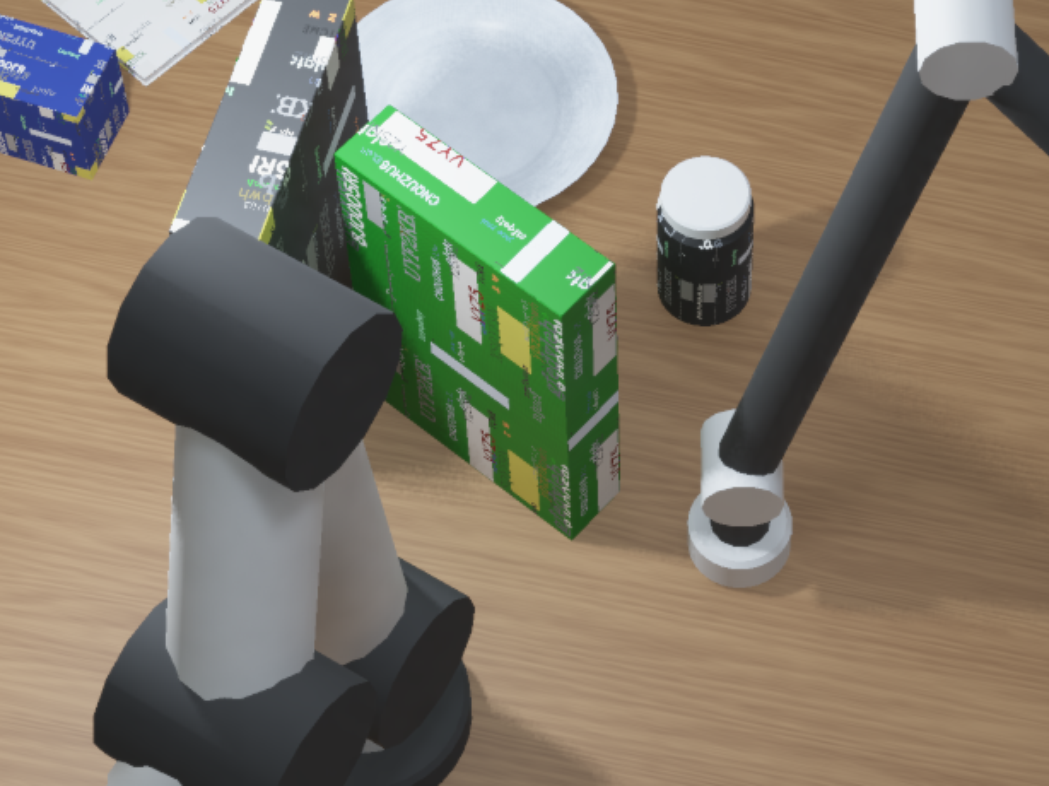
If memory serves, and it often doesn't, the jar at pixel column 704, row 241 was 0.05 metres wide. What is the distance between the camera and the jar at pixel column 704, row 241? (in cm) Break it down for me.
True span: about 6.6 cm
Edges: (658, 241), (752, 241)
Span in pixels = 752 - 658 = 94 px
Focal length: about 3390 px
Distance from the camera = focal length * true span / span in pixels = 3390 * 6.6 / 94 = 238.0 cm
